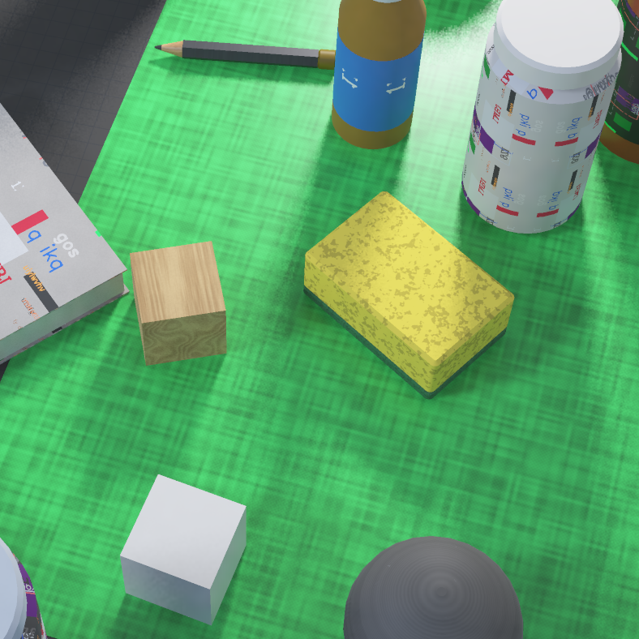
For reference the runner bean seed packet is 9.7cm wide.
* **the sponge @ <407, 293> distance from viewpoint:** 79.4cm.
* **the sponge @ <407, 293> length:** 9.1cm.
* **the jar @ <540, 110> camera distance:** 76.4cm.
